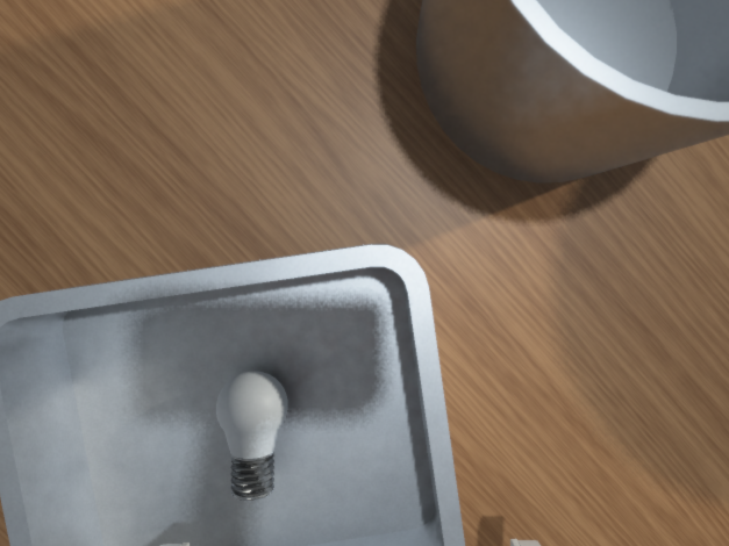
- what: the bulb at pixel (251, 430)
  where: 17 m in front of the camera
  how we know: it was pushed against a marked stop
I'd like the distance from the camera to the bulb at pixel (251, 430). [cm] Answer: Roughly 16.9 cm. The 17 m figure must have the wrong number or unit.
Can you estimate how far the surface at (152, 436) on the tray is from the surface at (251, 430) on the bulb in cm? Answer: 4.6 cm
